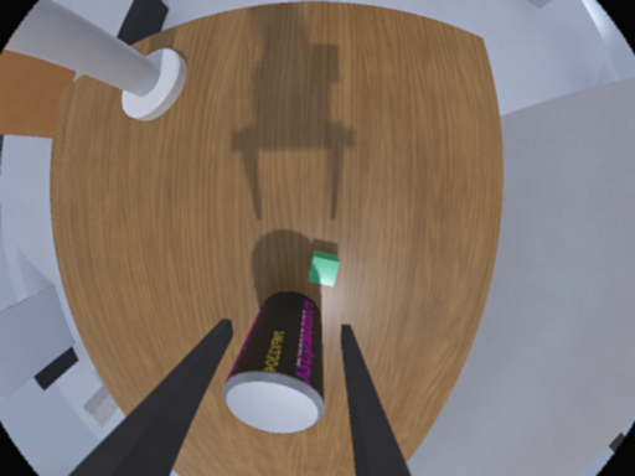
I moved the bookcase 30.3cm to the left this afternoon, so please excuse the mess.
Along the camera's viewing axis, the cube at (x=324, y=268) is 19.6cm out.
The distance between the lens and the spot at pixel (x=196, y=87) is 18.3cm.
